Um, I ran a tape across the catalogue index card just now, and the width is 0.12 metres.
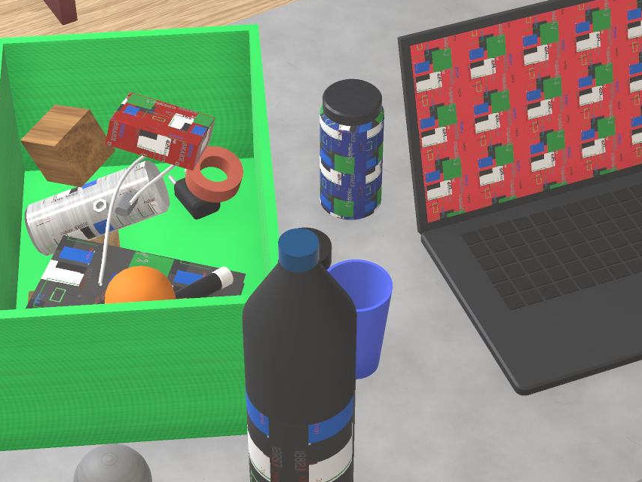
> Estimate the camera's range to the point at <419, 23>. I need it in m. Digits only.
1.9
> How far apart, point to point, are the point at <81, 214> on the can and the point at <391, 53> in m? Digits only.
0.47
